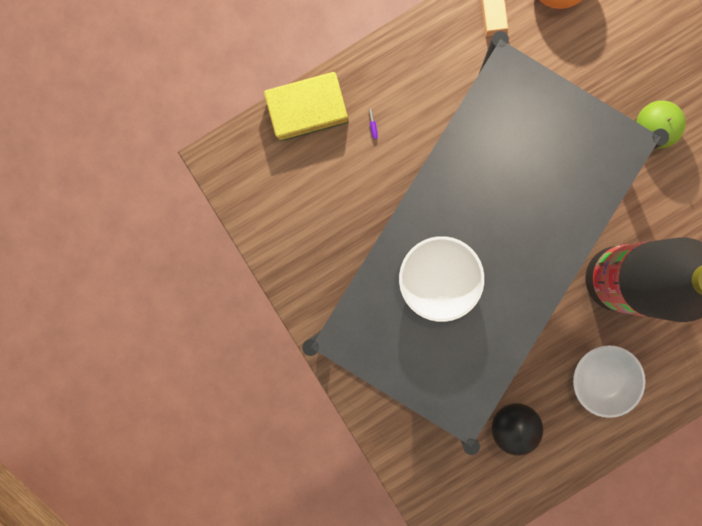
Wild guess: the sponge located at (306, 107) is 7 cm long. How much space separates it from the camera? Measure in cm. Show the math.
Actual size: about 9.6 cm
Edge pixels: (270, 116), (341, 97)
Size in the image = sqrt((341 - 270)^2 + (116 - 97)^2) = 73 px
Focal length: about 740 px
Depth = focal length * actual size / size in the image = 740 * 9.6 / 73 = 97.3 cm
